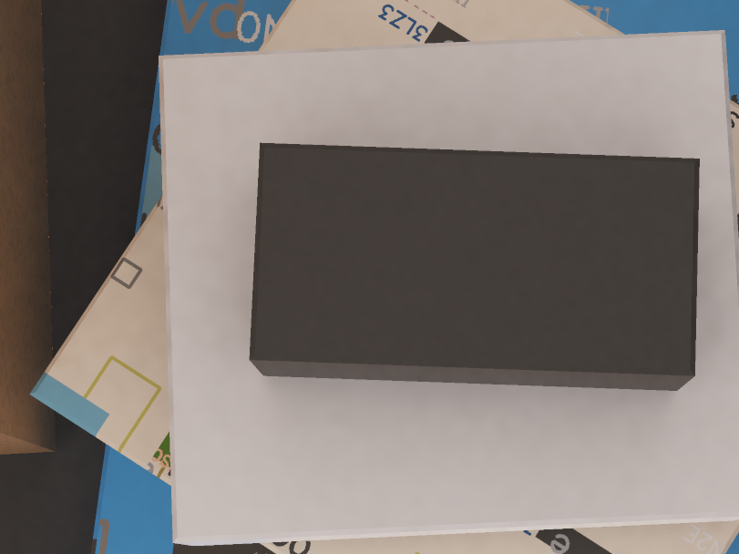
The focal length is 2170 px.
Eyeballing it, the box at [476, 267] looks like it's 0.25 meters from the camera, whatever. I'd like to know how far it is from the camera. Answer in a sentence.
The camera depth at the box at [476, 267] is 0.304 meters.
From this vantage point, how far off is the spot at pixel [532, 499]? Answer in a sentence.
The distance between the lens and the spot at pixel [532, 499] is 0.325 meters.
